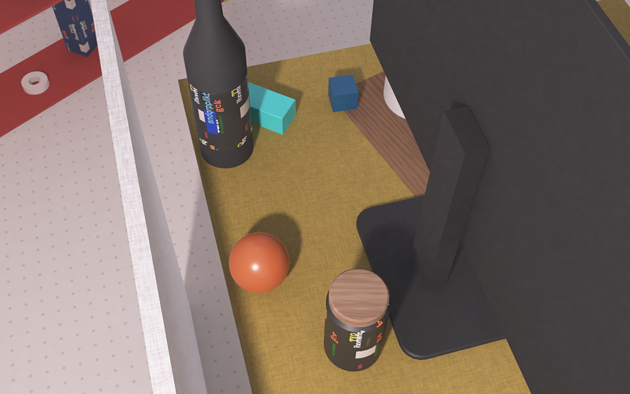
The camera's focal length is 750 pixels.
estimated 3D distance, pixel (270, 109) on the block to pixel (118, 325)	853 millimeters
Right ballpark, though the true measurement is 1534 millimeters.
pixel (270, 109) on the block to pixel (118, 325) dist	1534 millimeters
